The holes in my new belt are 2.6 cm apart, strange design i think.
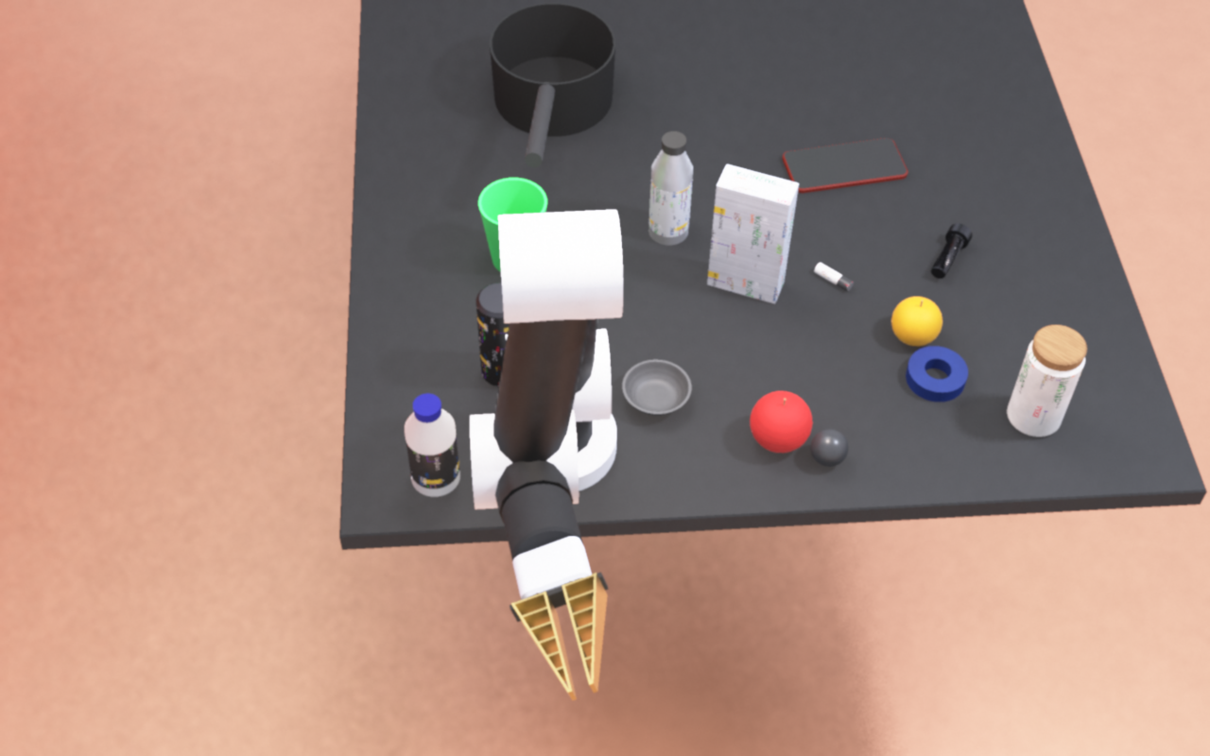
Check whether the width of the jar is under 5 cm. No.
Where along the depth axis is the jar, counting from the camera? 176 cm.
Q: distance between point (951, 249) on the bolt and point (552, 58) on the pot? 64 cm.
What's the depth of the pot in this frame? 225 cm.
